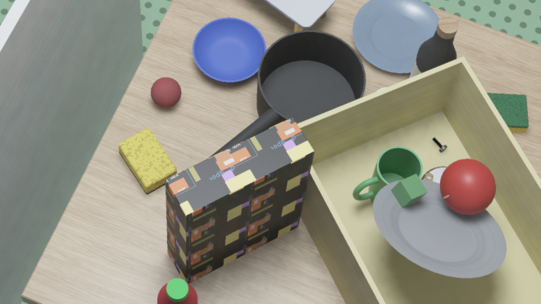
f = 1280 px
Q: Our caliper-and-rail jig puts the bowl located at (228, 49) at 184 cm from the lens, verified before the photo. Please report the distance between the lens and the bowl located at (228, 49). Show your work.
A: Distance = 184.0 cm (from the question)
So the depth is 184.0 cm.
